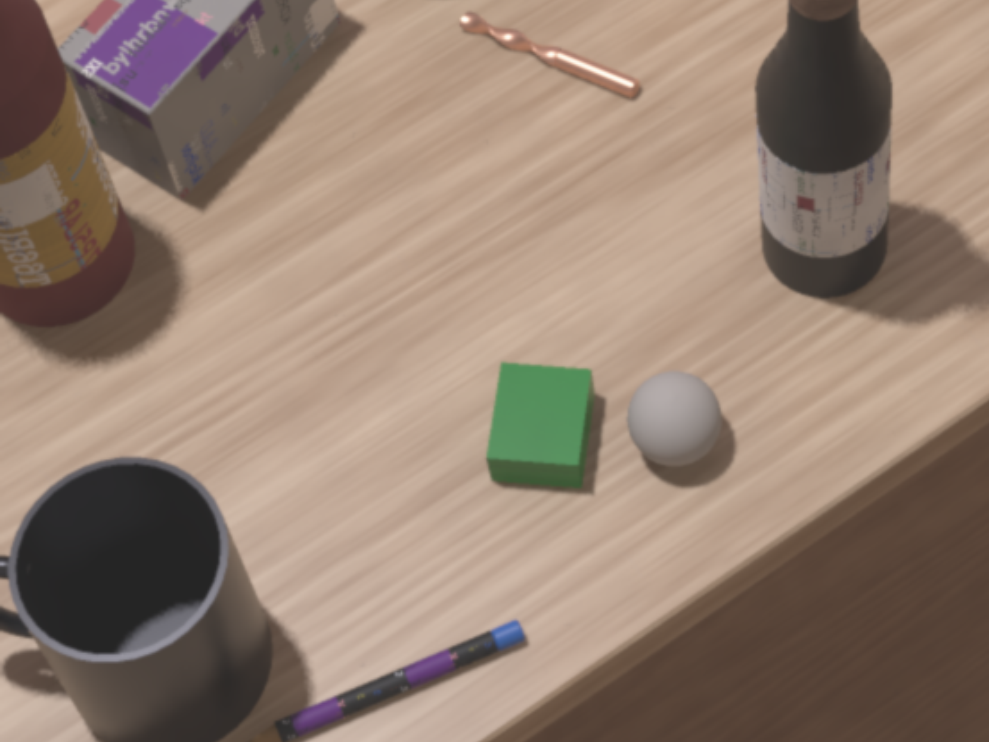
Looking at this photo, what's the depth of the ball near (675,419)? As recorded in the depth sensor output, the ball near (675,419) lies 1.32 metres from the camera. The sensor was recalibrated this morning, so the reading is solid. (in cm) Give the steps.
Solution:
Depth = 132.0 cm (your figure)
There's nothing to calculate: the depth is 132.0 cm.
